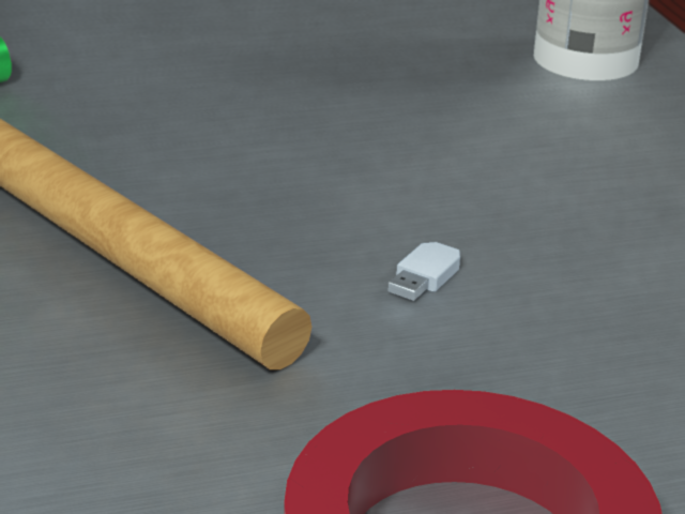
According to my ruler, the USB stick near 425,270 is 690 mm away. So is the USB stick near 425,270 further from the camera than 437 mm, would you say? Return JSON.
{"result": true}
